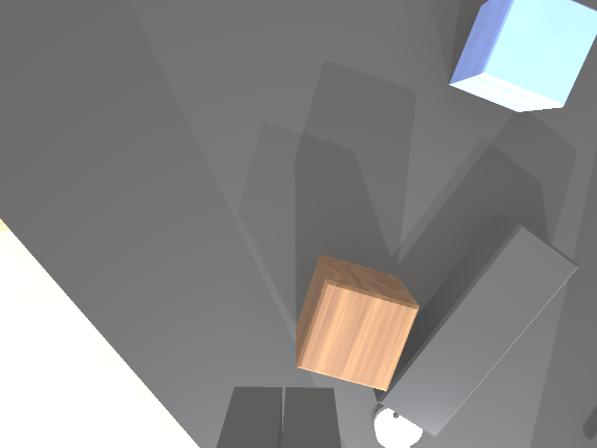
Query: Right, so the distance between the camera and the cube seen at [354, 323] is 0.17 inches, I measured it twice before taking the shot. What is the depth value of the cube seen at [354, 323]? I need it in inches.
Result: I think there's been a mix-up: it looks like 7.2 inches, not 0.17 inches.
